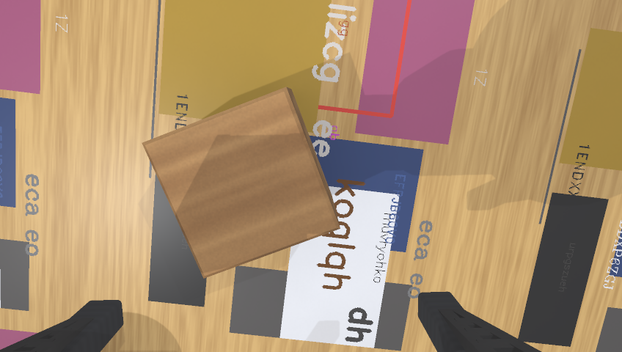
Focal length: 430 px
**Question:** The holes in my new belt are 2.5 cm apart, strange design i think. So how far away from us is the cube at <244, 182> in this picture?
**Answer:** Roughly 11.8 cm.

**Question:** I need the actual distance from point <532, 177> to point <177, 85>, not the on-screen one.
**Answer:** Estimated: 13.7 cm.

